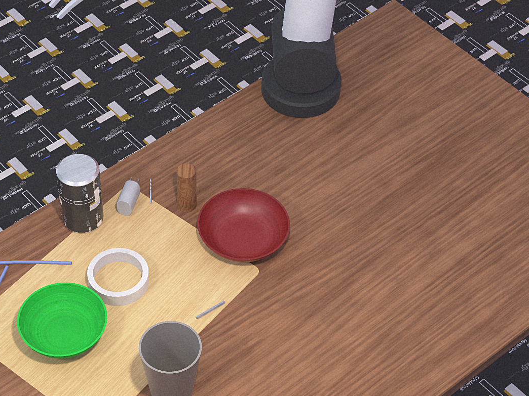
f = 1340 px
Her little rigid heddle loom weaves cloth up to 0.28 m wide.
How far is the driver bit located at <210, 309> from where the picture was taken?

The z-distance from the camera to the driver bit located at <210, 309> is 2.02 m.

